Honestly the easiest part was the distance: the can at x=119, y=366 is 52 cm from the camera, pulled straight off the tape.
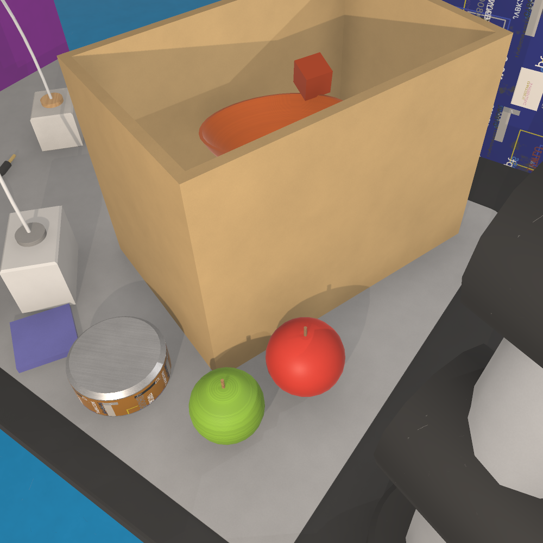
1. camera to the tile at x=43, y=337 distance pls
58.1 cm from the camera.
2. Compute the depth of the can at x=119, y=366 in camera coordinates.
The camera is 52 cm from the can at x=119, y=366.
